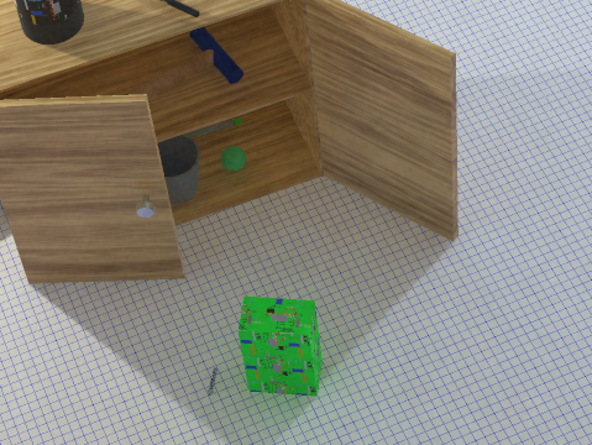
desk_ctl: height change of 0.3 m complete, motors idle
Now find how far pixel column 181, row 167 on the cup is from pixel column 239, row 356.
approx. 0.35 m
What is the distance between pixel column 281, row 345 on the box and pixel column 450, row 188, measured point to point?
approx. 0.36 m
